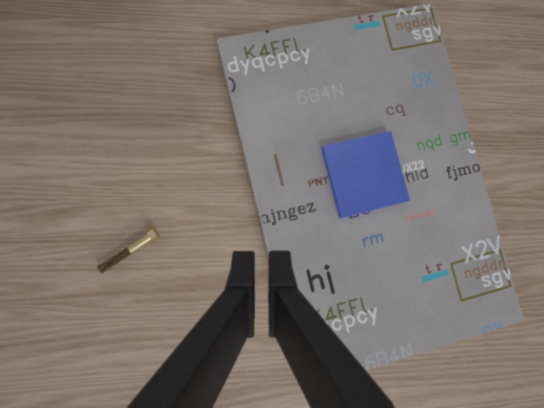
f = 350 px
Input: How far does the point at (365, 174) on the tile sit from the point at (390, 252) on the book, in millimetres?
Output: 58
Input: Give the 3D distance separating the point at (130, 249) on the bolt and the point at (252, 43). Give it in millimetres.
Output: 166
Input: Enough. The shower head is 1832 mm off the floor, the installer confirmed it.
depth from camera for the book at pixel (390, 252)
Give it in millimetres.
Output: 250
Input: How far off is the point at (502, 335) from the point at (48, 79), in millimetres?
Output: 379
